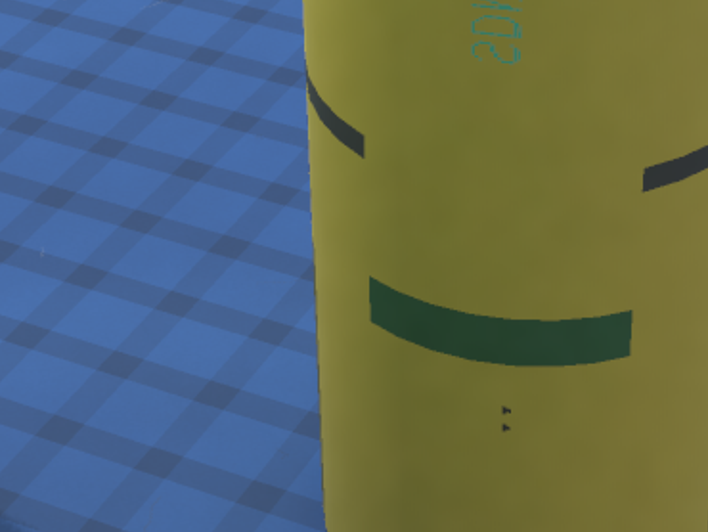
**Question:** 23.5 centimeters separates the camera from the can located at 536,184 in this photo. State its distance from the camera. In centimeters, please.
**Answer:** The depth is 23.5 centimeters.

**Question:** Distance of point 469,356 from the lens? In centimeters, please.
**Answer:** That's 25 centimeters.

